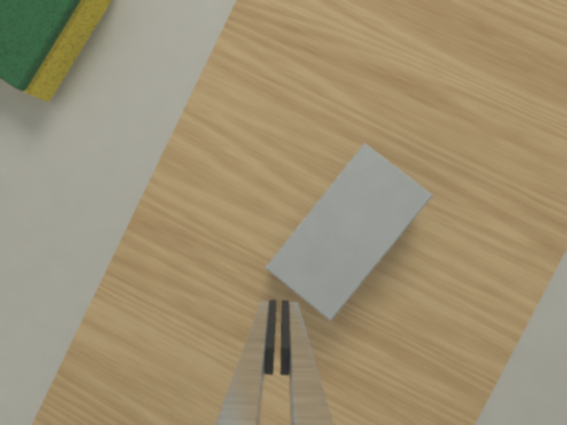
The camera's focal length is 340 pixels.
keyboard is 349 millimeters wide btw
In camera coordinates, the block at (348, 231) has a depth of 186 millimeters.
